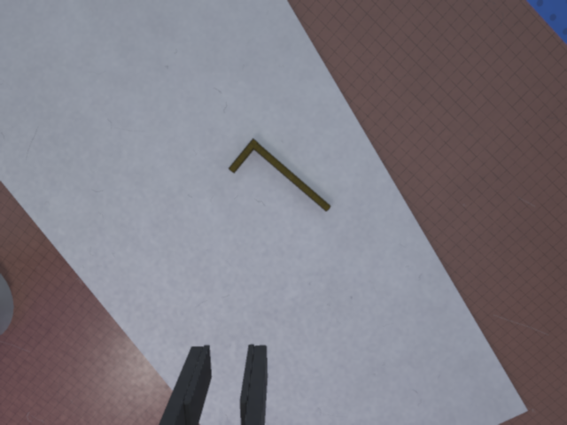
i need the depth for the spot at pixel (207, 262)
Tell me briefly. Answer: Estimated at 29.5 centimeters.
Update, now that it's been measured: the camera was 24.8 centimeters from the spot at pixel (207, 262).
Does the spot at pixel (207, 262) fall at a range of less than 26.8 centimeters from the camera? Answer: yes
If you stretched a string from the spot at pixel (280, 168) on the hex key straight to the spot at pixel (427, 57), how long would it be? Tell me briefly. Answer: Straight line: 10.8 centimeters.
